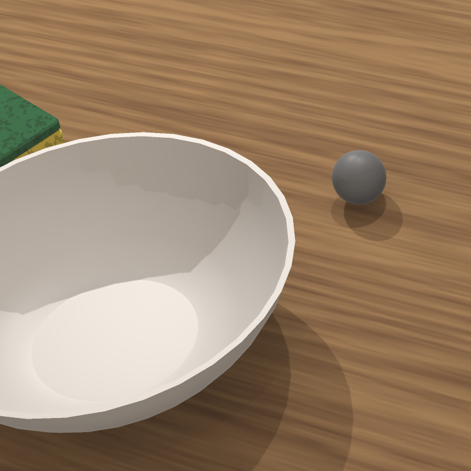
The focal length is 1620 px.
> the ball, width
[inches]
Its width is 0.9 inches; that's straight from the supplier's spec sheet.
0.9 inches.
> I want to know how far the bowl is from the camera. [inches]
About 26.8 inches.
